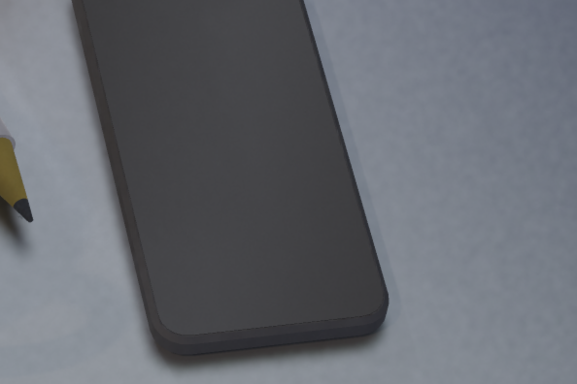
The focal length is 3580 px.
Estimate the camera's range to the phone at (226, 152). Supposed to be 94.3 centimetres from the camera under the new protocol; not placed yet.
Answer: about 105.6 centimetres
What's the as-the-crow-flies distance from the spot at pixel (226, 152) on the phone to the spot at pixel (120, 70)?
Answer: about 4.3 centimetres
